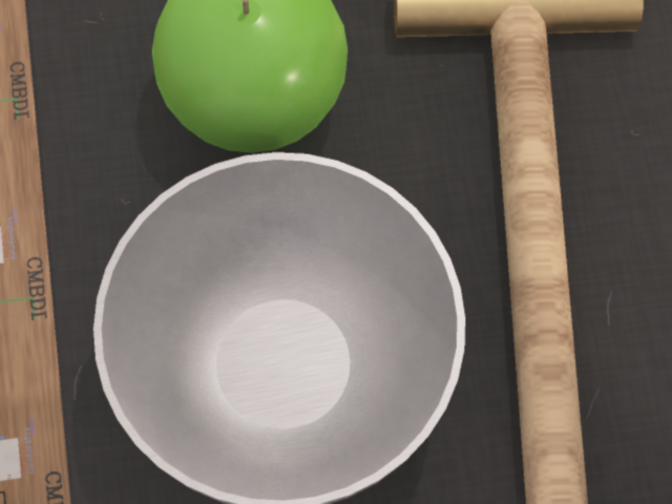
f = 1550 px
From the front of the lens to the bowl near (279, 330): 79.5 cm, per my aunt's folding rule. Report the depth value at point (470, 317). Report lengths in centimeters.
~80.3 centimetres.
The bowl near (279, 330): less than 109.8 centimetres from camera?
Yes.
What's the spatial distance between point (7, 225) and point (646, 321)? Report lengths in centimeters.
~116 centimetres.
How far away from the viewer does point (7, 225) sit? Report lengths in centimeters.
~182.3 centimetres.
